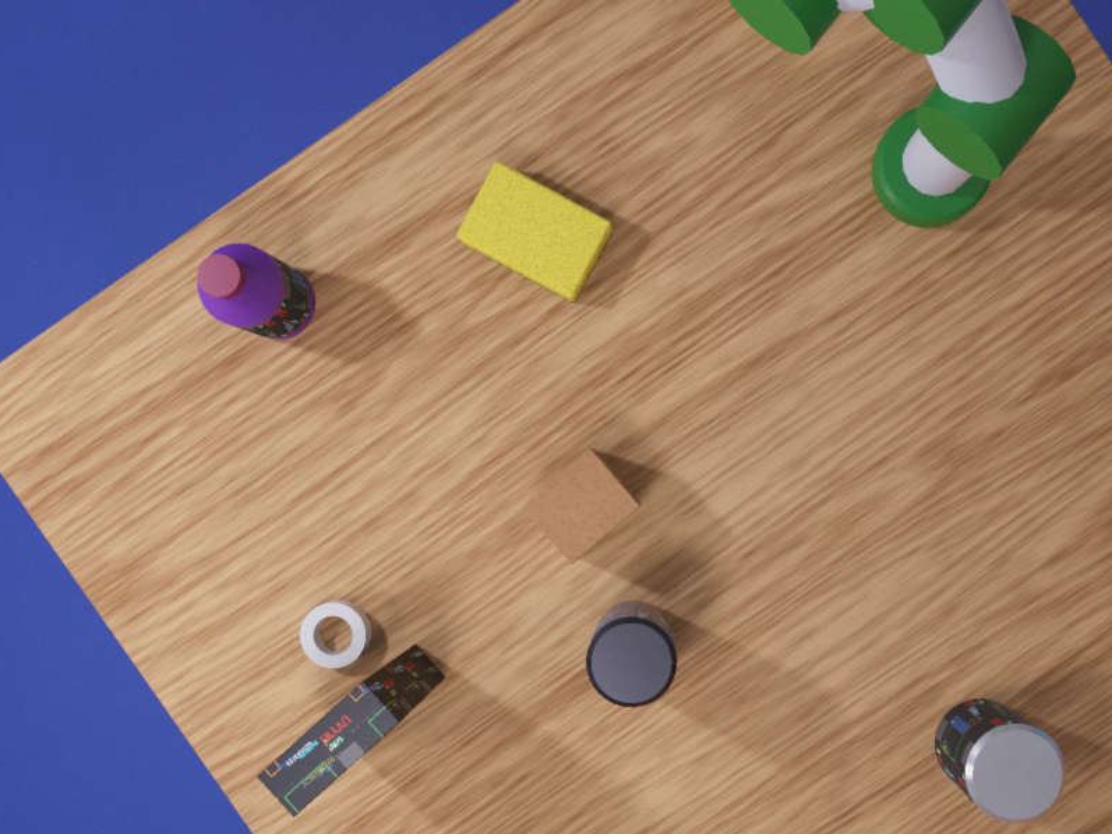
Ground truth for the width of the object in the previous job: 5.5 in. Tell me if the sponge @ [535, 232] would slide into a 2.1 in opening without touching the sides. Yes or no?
No.
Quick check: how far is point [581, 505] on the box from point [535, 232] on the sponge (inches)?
8.7 in.
